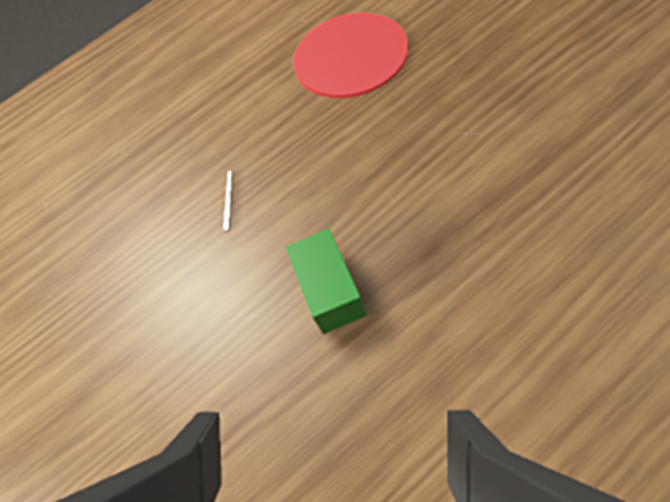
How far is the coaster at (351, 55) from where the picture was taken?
About 0.402 meters.
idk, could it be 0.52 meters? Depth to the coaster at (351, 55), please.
About 0.402 meters.
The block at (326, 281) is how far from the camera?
About 0.274 meters.
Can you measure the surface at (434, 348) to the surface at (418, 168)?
About 0.134 meters.
